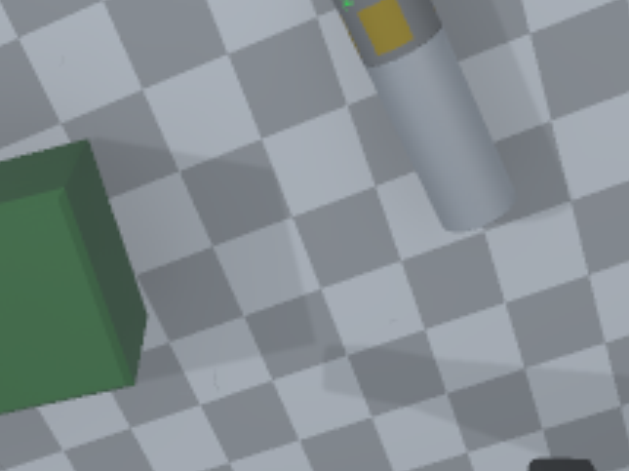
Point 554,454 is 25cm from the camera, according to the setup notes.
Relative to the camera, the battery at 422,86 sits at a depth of 19cm.
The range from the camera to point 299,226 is 22cm.
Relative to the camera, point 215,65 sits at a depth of 20cm.
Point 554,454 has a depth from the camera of 25cm.
